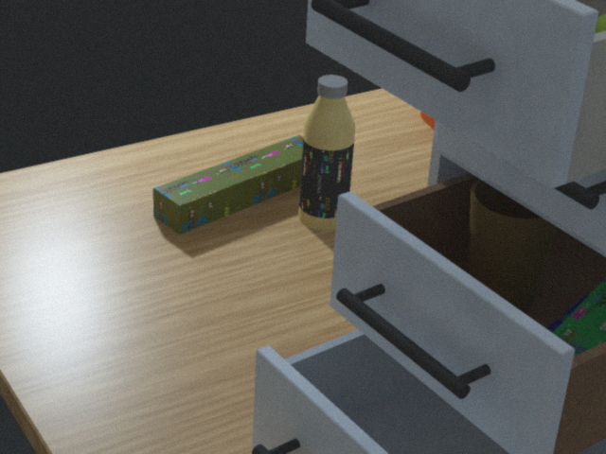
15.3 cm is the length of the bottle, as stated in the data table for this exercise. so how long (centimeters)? 15.3 cm
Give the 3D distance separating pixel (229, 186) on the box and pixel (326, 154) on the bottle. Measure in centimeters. about 10.6 cm
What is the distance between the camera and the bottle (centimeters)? about 116.3 cm
